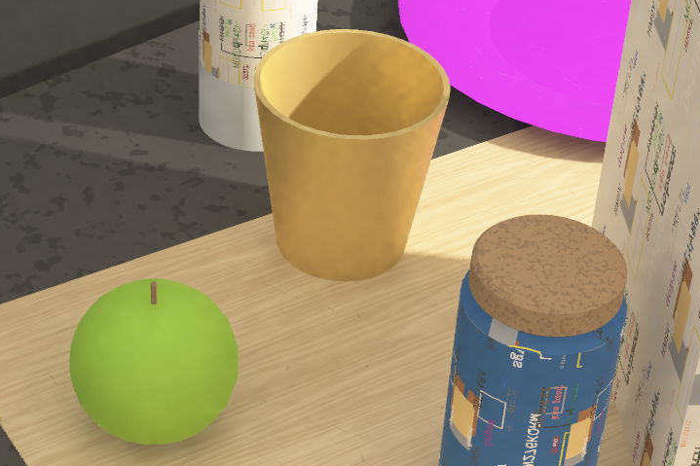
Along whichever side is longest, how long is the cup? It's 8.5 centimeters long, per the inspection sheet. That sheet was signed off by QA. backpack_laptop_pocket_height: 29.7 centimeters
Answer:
8.5 centimeters.
